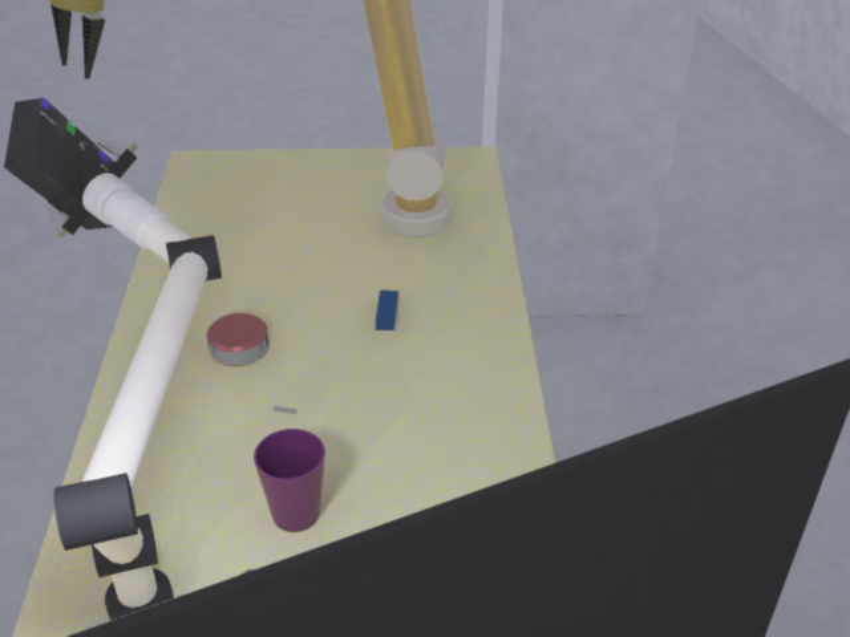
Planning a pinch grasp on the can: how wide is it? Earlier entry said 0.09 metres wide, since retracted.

0.08 metres

